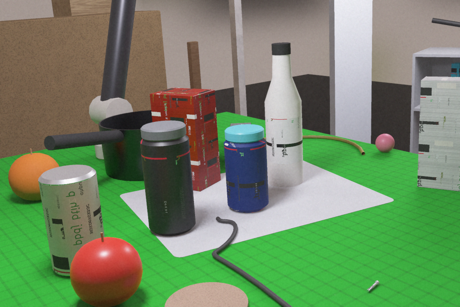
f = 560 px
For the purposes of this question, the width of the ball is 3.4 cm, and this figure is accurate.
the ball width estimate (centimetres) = 3.4
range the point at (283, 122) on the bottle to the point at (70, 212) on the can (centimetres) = 38.1
